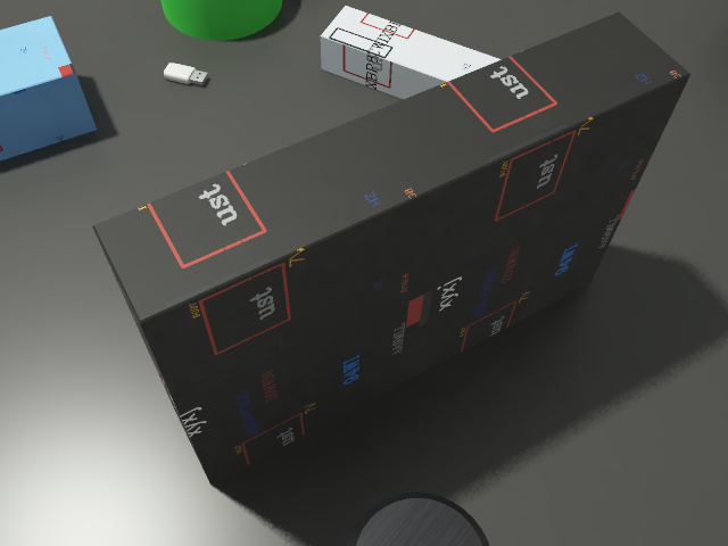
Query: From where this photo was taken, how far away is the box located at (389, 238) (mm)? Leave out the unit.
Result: 368
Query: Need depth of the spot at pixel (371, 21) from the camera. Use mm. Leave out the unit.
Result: 666
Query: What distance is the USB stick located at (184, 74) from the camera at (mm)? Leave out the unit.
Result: 667
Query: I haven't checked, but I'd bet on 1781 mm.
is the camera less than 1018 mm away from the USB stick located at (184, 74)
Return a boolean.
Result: True
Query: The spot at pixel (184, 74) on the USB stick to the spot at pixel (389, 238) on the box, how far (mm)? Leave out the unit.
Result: 373
